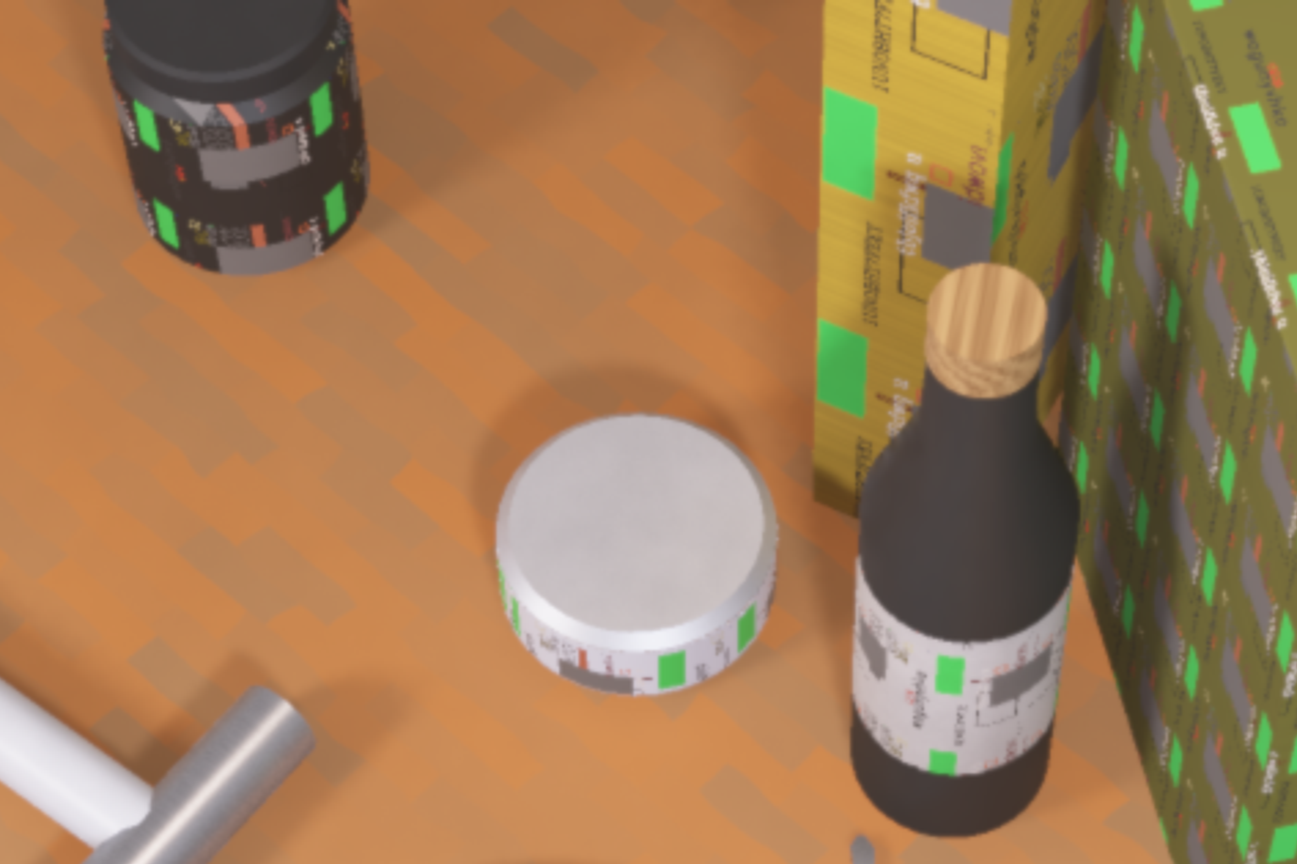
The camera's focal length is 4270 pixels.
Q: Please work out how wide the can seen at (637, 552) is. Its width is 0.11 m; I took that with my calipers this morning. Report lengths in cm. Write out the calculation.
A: Actual span ≈ 11.0 cm (as stated)
Answer: 11.0 cm
